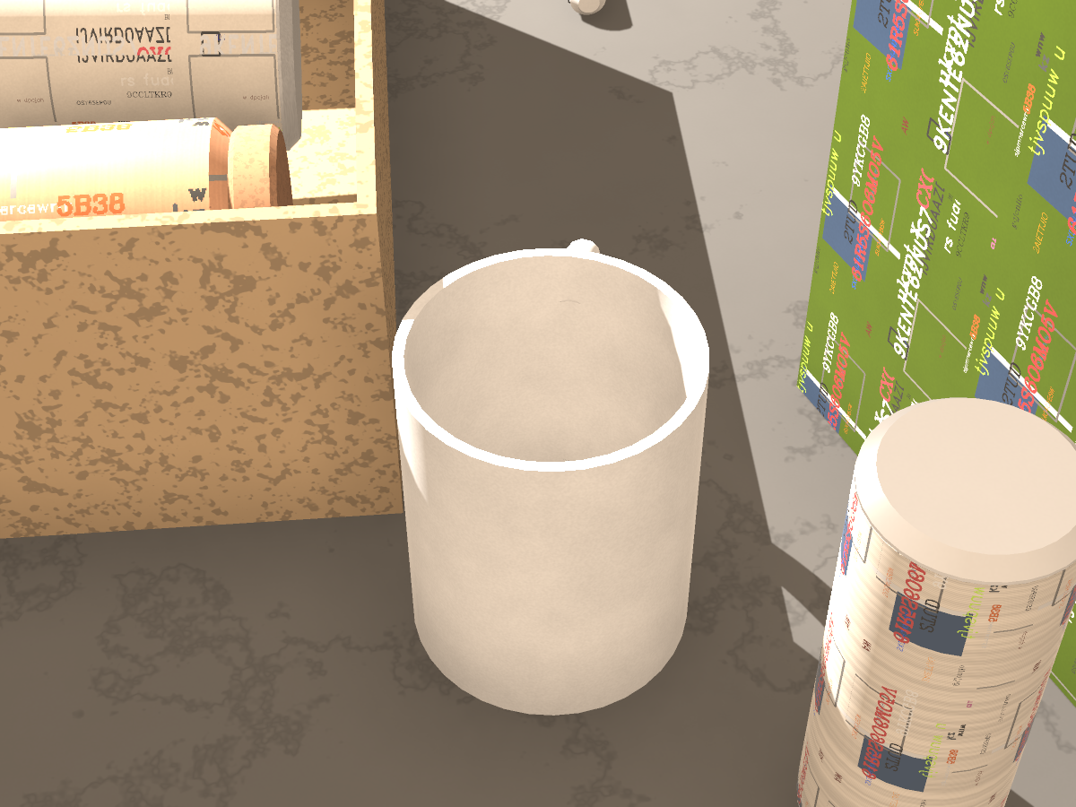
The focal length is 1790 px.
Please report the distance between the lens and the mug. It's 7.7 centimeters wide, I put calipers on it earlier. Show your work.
Actual size ≈ 7.7 cm (your figure)
Edges: (404, 491), (699, 465)
Size in the image = √((699 − 404)² + (491 − 465)²) = 296 px
Distance from the camera = focal length × actual size / size in the image = 1790 × 7.7 / 296 = 46.6 cm
